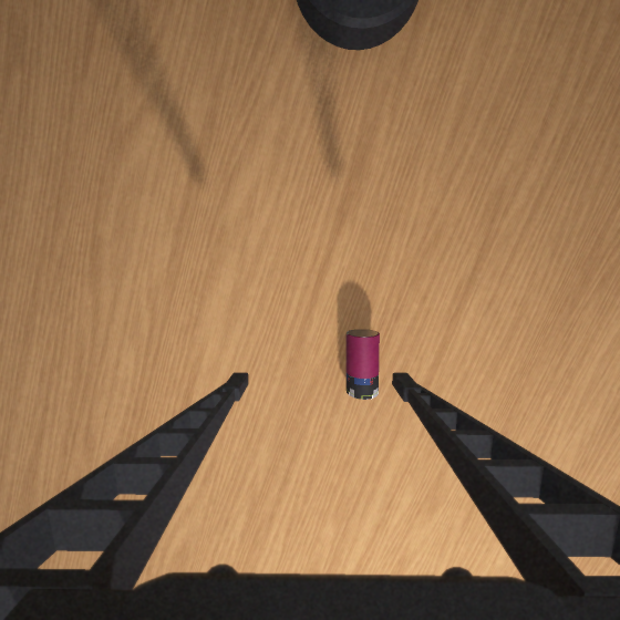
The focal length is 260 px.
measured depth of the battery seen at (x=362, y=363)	19.4 centimeters
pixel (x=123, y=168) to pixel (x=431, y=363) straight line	29 centimeters
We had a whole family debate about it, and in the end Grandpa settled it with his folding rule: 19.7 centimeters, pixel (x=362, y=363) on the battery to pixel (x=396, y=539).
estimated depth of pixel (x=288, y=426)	23 centimeters
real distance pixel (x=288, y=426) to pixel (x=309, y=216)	18.1 centimeters
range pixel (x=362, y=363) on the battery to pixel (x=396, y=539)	19.7 centimeters
